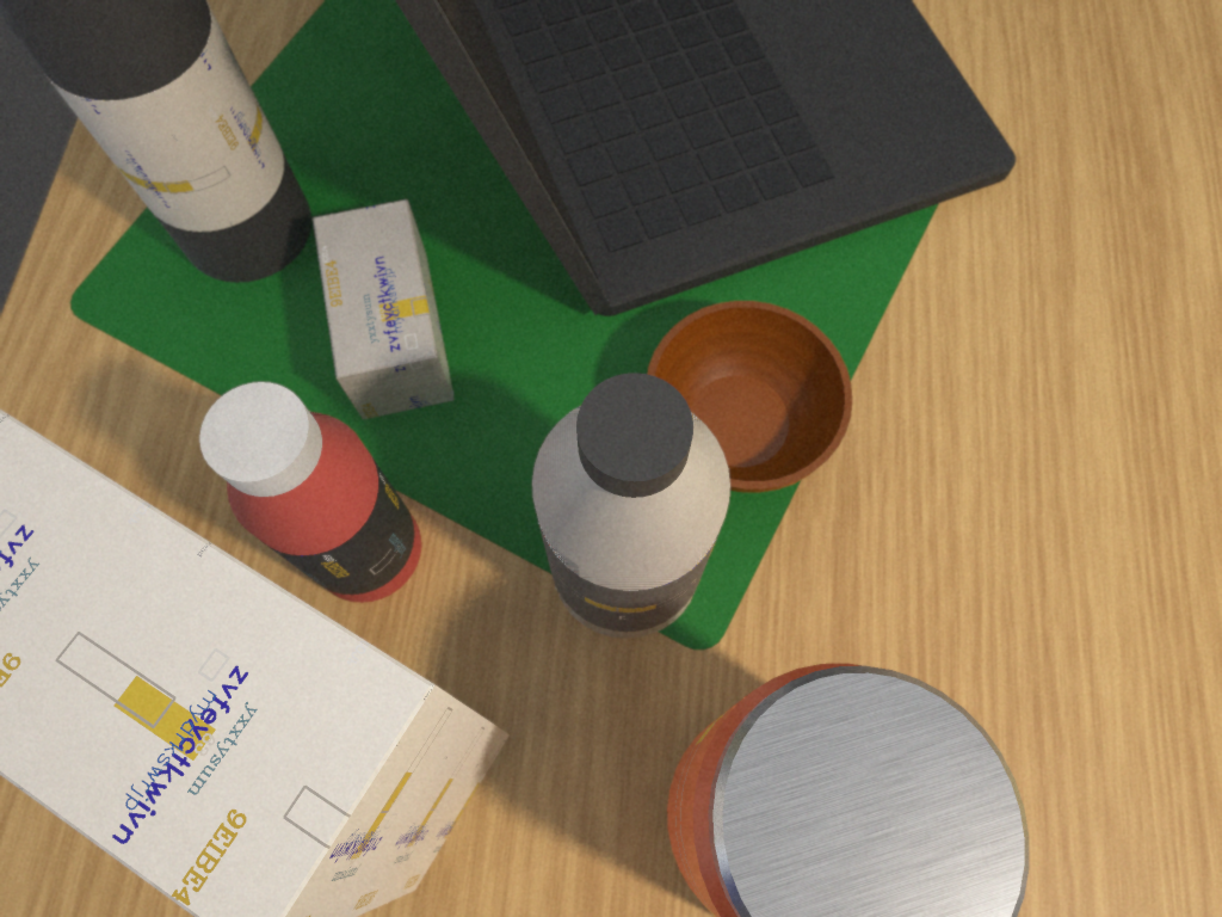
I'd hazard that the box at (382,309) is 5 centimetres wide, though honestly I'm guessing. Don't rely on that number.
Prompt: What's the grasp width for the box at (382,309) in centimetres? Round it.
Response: 4 centimetres.

